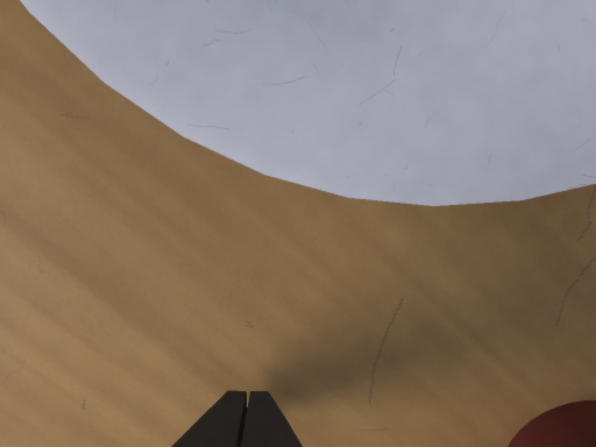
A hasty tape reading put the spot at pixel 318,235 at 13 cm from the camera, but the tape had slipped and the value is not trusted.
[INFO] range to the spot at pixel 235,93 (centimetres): 7.3
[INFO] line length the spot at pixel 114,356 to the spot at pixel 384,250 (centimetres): 6
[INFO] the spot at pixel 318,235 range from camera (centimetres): 9.4
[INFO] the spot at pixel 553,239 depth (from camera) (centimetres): 9.3
